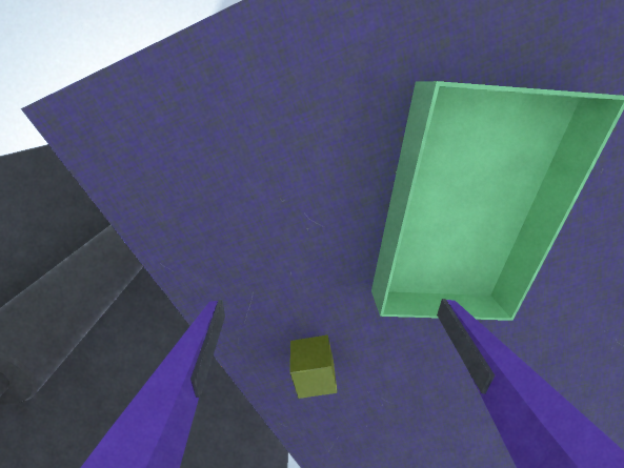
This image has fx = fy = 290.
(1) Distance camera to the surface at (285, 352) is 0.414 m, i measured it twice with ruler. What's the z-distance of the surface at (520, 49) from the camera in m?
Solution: 0.254 m.
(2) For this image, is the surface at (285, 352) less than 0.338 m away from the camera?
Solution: No.
